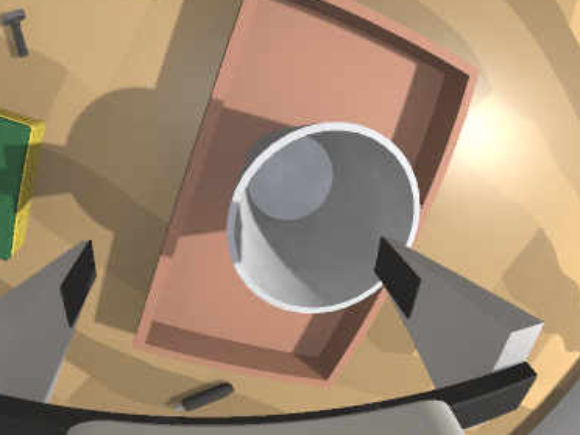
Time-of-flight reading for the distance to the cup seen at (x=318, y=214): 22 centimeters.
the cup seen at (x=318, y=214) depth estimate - 22 centimeters
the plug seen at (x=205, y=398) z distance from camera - 26 centimeters
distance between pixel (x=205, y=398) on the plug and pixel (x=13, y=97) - 25 centimeters
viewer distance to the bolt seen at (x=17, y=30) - 15 centimeters
